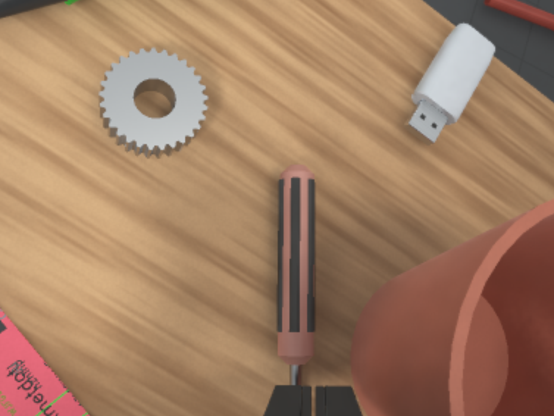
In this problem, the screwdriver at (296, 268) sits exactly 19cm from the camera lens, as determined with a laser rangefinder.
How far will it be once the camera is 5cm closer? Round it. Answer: Going by the figure you gave, it's 14cm.
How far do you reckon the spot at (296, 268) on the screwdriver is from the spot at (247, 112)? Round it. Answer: I get 5cm.
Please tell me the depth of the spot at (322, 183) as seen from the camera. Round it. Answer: Depth: 21cm.
